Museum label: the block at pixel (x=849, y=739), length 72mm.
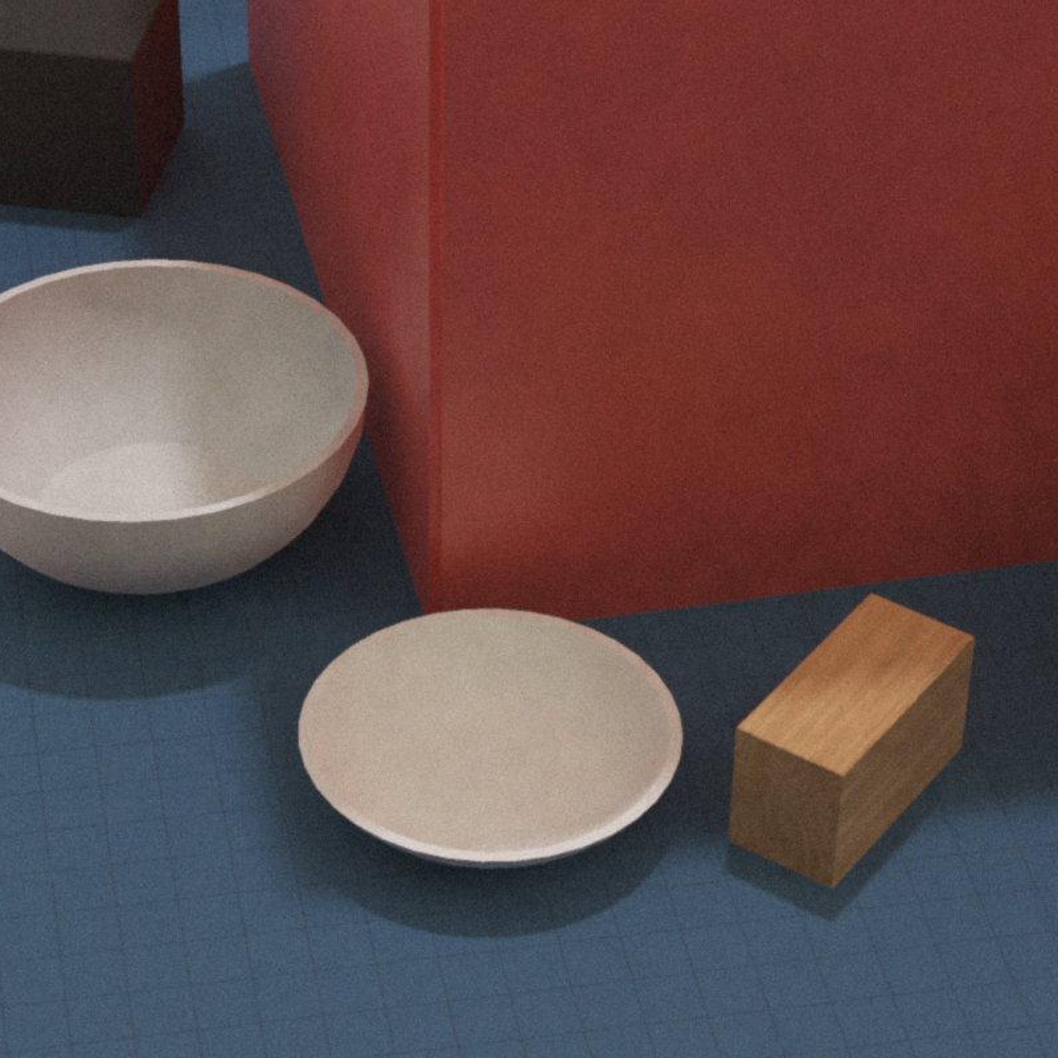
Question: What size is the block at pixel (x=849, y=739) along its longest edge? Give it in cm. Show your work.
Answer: Actual size ≈ 7.2 cm (from the question)
Answer: 7.2 cm
